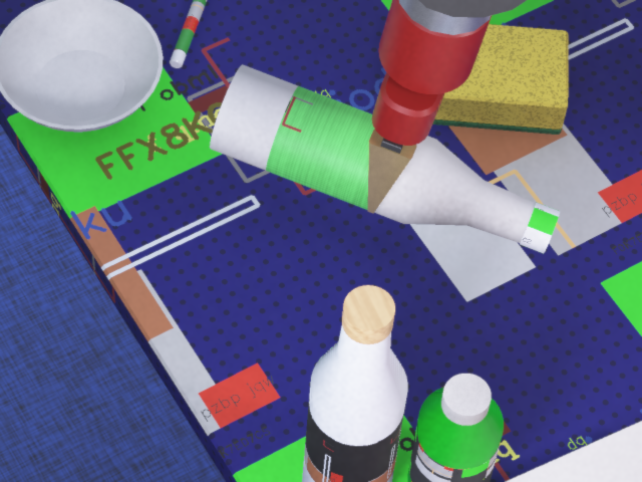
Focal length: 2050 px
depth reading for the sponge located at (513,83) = 152 centimeters
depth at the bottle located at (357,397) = 123 centimeters
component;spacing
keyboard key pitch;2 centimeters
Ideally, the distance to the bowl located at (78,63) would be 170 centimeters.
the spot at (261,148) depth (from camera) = 134 centimeters
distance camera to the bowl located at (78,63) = 155 centimeters
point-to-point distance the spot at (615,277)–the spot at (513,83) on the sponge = 16 centimeters
